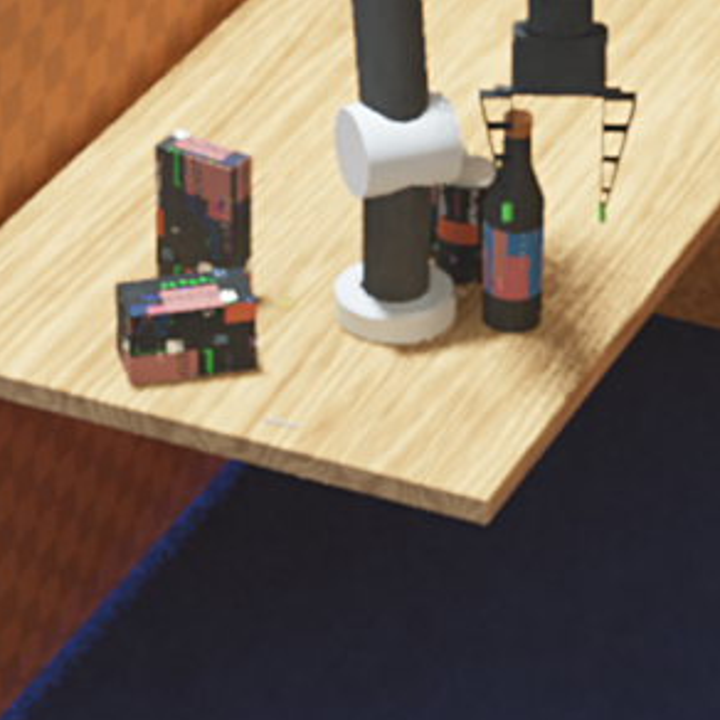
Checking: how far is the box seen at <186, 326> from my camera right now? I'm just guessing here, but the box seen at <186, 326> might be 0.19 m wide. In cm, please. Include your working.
True size: about 13.4 cm
Edge pixels: (117, 334), (254, 317)
Size in pixels = sqrt((254 - 117)^2 + (334 - 317)^2) = 138 px
Focal length: about 4200 px
Distance from the camera = focal length * true size / size in pixels = 4200 * 13.4 / 138 = 407.8 cm
